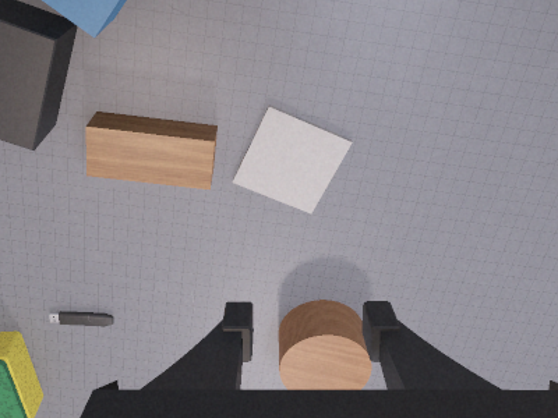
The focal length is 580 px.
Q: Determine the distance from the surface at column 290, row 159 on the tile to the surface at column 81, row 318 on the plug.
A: The straight-line distance between the surface at column 290, row 159 on the tile and the surface at column 81, row 318 on the plug is 18.9 centimetres.
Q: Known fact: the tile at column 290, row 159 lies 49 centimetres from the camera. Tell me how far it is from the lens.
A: Relative to the camera, the tile at column 290, row 159 sits at a depth of 49 centimetres.
